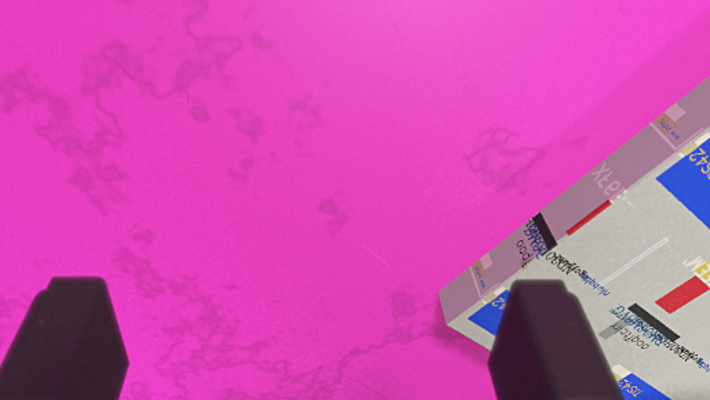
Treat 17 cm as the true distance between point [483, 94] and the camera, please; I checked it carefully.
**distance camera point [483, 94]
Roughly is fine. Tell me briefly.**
It's 17 cm away.

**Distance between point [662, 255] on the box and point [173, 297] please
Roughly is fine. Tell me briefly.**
It comes to 16 cm.

